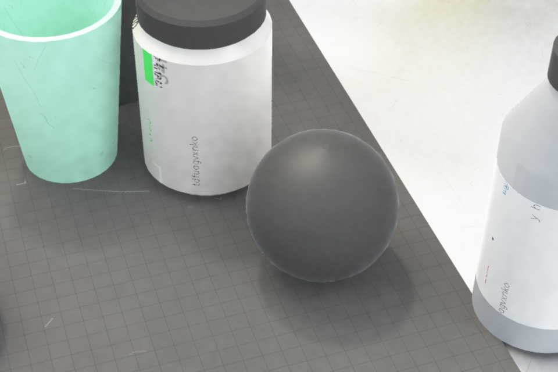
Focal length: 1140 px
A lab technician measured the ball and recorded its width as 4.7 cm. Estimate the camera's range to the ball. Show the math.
True size = 4.7 cm (your figure)
Edges: (246, 205), (398, 205)
Apparent size = 398 - 246 = 152 px
Depth = focal length * true size / apparent size = 1140 * 4.7 / 152 = 35.2 cm
